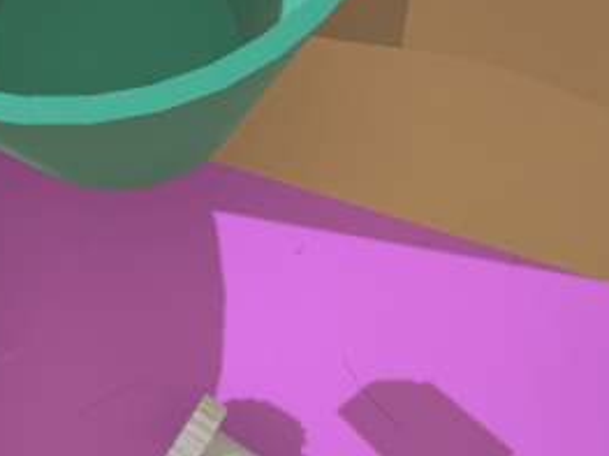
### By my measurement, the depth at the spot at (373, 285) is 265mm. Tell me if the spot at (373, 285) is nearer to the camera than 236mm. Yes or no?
No

